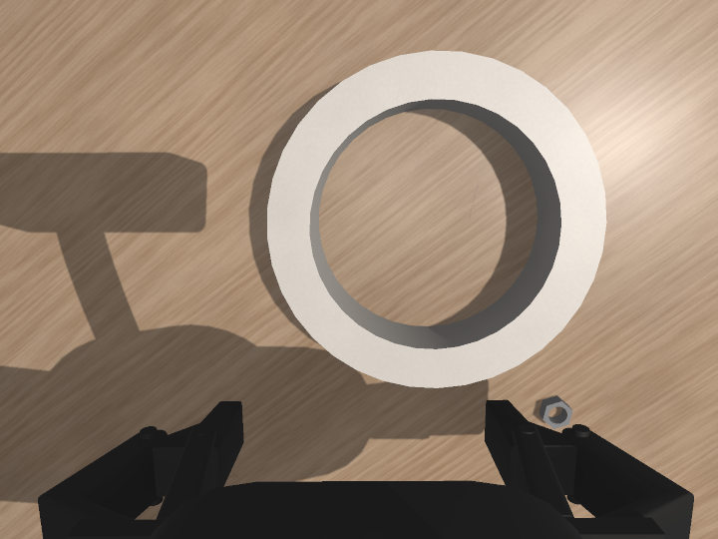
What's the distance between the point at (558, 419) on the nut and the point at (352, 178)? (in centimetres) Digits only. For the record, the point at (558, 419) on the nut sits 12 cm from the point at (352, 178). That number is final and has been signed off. 12
